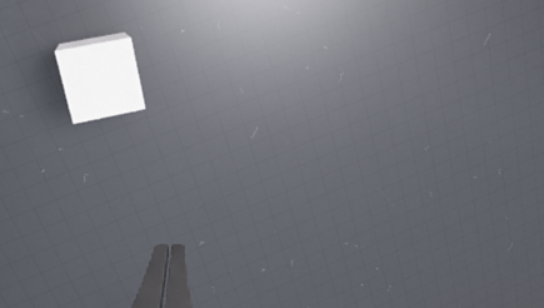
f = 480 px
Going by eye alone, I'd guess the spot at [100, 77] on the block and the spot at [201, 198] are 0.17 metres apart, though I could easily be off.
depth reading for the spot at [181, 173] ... 0.35 metres
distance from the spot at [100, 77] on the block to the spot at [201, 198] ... 0.13 metres
